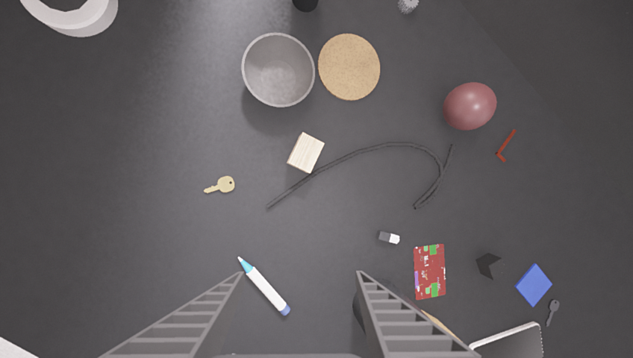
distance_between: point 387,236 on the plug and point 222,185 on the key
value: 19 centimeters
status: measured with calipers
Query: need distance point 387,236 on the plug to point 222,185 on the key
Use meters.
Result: 0.19 m
